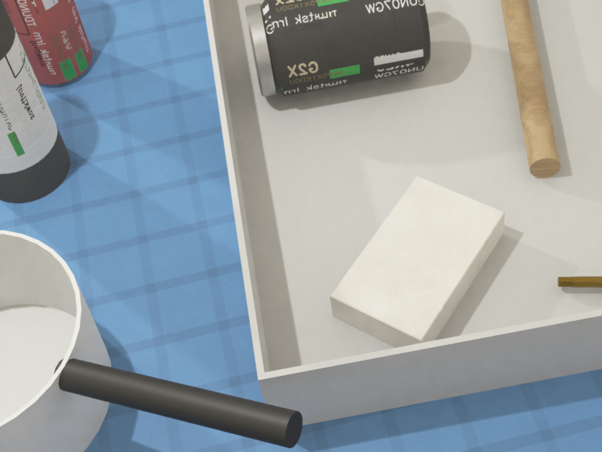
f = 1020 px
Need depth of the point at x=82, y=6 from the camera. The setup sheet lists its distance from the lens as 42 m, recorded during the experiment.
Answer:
That 42 m doesn't fit this picture. I'd estimate 1.029 m.
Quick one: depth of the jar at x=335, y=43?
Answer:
Around 0.854 m
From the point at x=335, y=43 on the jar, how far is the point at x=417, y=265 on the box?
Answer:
Around 0.213 m
